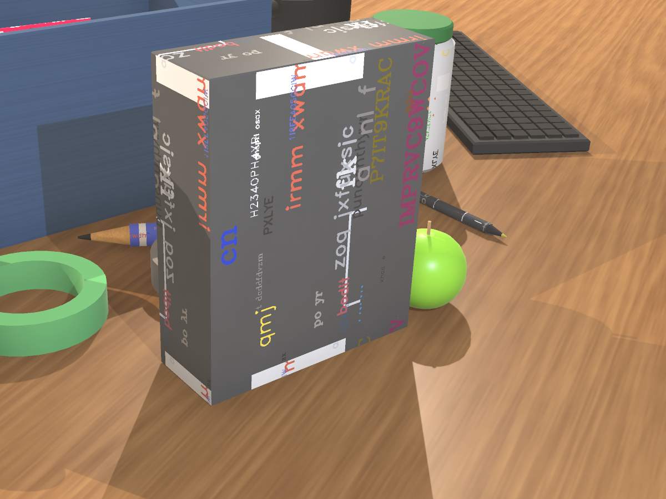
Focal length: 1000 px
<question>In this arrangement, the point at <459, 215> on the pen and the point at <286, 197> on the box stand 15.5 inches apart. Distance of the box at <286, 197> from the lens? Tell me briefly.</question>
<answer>It's 29.2 inches away.</answer>
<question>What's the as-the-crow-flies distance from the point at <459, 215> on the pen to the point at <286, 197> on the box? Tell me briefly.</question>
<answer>15.5 inches, as you mentioned.</answer>
